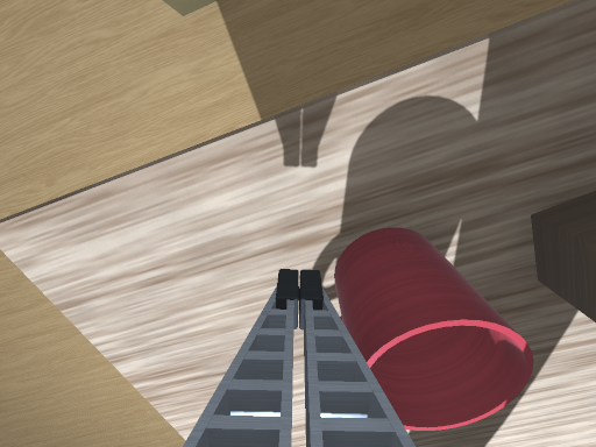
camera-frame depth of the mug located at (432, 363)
The mug located at (432, 363) has a depth from the camera of 15.2 centimeters.

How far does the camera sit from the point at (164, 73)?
The camera is separated from the point at (164, 73) by 78.7 centimeters.

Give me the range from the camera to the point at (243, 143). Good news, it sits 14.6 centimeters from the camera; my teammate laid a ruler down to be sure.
The depth at the point at (243, 143) is 14.6 centimeters.

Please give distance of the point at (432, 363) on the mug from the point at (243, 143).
Between the point at (432, 363) on the mug and the point at (243, 143), the distance is 17.1 centimeters.

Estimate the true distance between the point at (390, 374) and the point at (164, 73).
A straight line from the point at (390, 374) to the point at (164, 73) would be 96.3 centimeters long.

